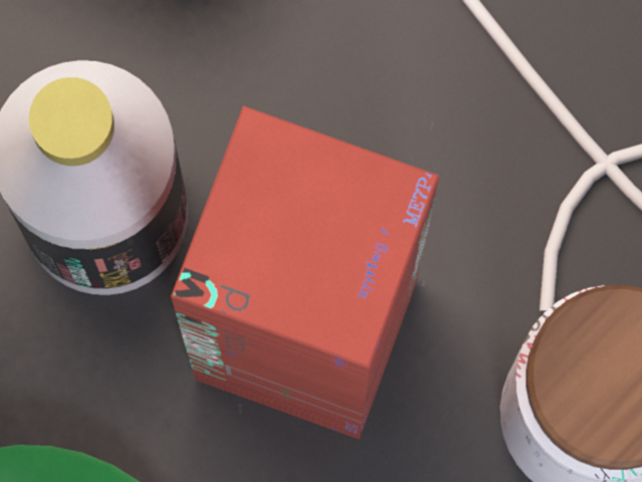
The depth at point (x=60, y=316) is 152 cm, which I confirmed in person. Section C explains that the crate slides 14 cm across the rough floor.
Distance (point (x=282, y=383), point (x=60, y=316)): 17.6 cm
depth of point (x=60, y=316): 152 cm
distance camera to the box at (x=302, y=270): 125 cm
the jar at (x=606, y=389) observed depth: 135.9 cm
